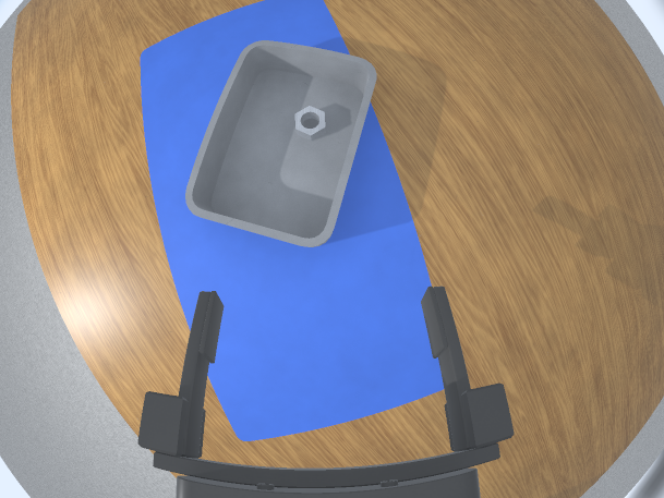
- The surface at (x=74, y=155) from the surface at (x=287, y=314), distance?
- Estimated: 0.327 metres.
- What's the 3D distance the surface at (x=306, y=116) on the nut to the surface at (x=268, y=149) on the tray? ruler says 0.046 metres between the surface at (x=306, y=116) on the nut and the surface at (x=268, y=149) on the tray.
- No need to estimate: it's 0.046 metres.
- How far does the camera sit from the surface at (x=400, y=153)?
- It's 0.252 metres away.
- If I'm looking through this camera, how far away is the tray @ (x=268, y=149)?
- 0.247 metres.
